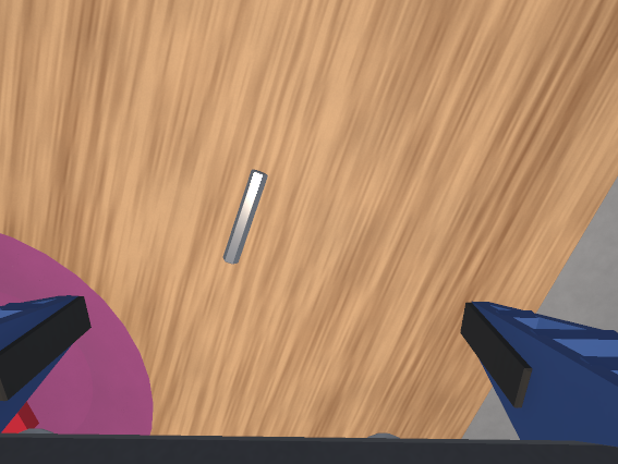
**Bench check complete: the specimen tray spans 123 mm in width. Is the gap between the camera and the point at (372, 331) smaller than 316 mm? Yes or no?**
yes

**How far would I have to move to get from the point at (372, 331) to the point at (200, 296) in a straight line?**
They're about 108 mm apart.

